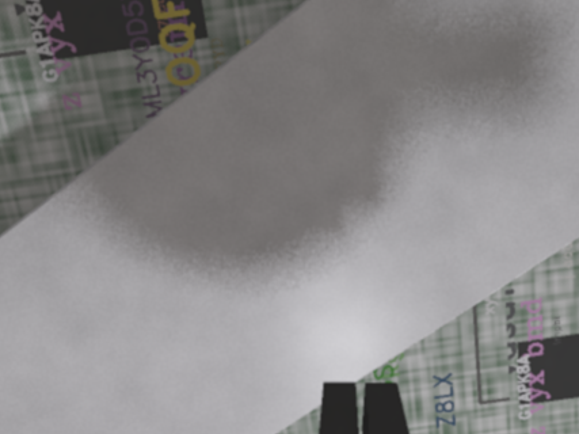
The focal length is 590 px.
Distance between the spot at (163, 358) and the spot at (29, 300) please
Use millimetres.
47 mm
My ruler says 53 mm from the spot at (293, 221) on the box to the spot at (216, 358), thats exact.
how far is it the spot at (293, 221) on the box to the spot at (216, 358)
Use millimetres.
53 mm
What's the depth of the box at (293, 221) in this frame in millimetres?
183 mm
